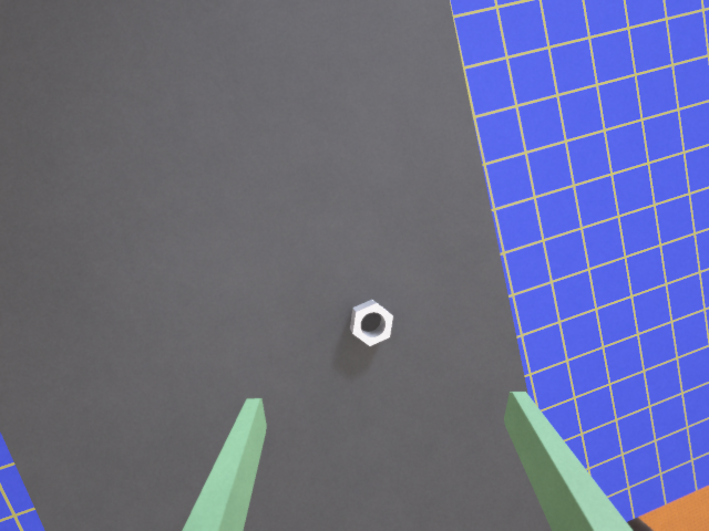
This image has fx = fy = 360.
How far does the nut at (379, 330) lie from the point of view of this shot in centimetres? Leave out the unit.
15.8

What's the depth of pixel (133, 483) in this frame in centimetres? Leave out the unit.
15.1

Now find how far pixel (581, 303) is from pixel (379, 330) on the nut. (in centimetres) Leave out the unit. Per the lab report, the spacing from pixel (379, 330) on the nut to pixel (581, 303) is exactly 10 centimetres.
10

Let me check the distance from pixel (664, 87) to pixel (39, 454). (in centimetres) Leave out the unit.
30.8

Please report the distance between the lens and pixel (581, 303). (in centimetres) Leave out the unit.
17.3

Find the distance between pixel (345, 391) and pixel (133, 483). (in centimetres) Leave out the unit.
9.3

